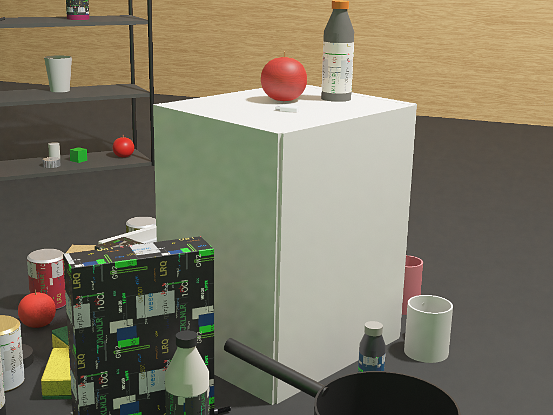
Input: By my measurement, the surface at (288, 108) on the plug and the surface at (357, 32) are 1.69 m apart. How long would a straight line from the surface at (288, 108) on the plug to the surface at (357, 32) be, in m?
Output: 1.69 m
